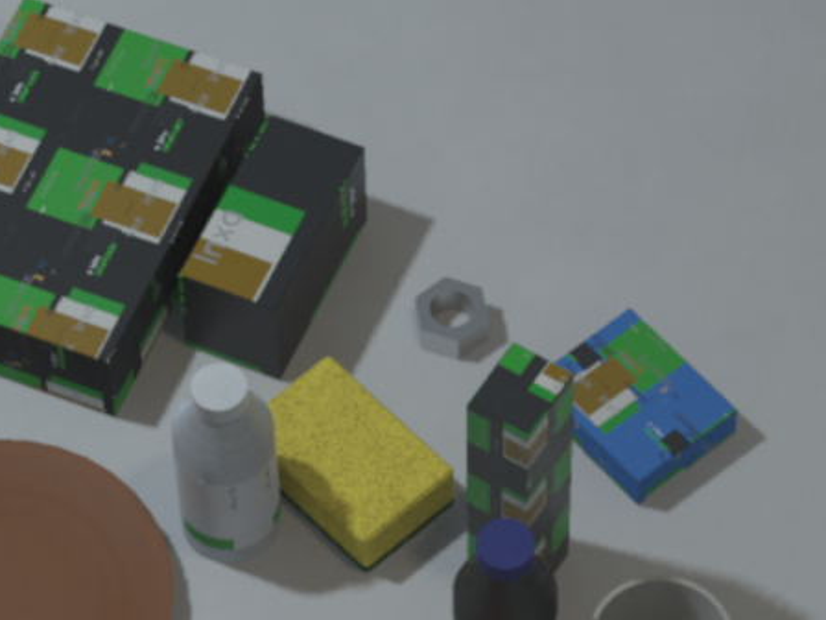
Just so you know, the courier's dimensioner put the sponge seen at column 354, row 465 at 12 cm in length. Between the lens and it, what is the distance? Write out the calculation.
Real size = 12.0 cm (as stated)
Edges: (277, 397), (419, 531)
Apparent size = √((419 − 277)² + (531 − 397)²) = 195 px
Focal length ≈ 4480 px
Distance from the camera = focal length × real size ÷ apparent size = 4480 × 12.0 ÷ 195 = 275.7 cm
